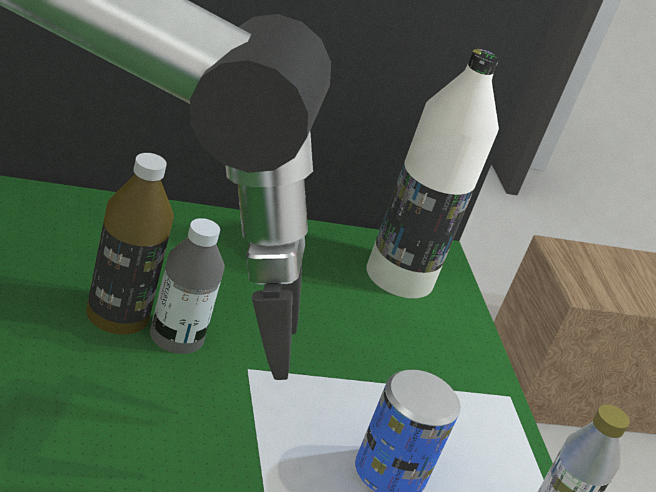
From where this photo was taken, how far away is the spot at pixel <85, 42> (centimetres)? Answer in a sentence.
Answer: The spot at pixel <85, 42> has a depth from the camera of 88 centimeters.
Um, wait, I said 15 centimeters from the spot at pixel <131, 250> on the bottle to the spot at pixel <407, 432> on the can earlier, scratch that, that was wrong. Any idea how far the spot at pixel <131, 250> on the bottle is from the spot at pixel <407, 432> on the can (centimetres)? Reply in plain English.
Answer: Straight-line distance, the spot at pixel <131, 250> on the bottle to the spot at pixel <407, 432> on the can: 32.5 centimeters.
